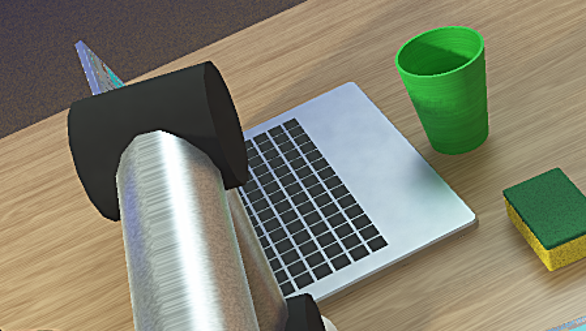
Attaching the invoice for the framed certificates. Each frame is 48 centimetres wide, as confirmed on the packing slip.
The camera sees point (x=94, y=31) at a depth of 307.8 centimetres.
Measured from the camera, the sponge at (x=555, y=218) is 74.2 centimetres away.
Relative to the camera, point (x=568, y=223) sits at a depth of 73.3 centimetres.
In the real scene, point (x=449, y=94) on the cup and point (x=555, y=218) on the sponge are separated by 16.9 centimetres, point to point.
